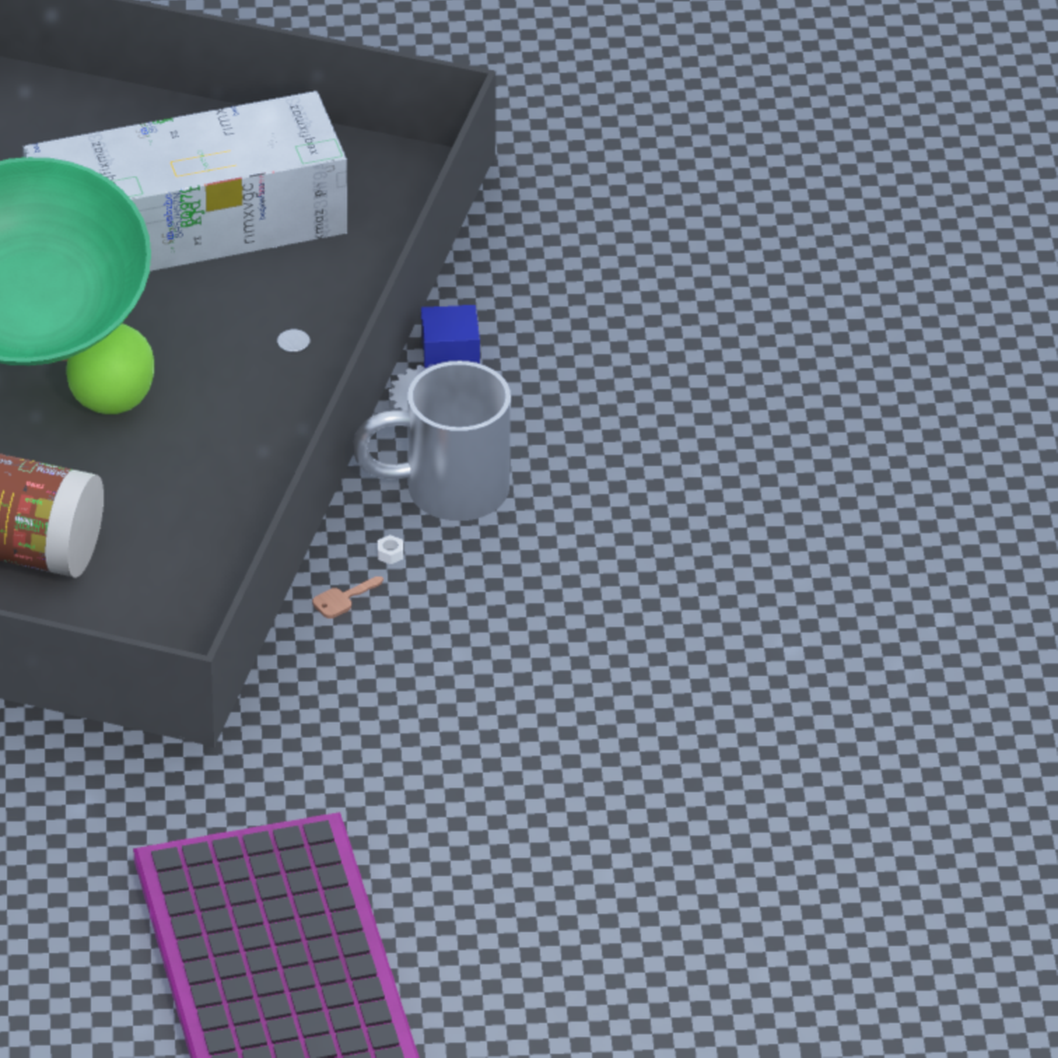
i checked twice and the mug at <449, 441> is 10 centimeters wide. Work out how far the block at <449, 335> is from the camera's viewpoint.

about 402 centimeters

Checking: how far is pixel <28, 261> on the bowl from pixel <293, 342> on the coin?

about 18 centimeters

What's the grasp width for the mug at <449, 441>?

10 centimeters

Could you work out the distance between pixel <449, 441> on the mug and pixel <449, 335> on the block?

about 16 centimeters

